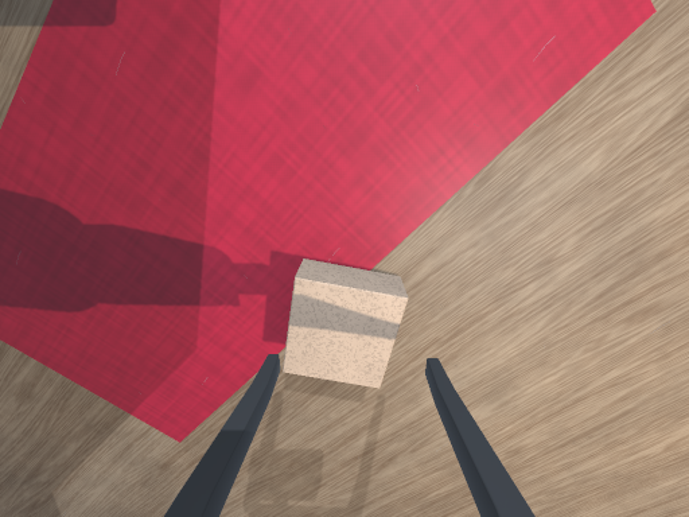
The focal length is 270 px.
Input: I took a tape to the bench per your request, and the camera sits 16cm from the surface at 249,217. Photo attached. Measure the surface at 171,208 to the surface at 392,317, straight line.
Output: around 14.3cm
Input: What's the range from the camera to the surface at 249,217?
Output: 16cm
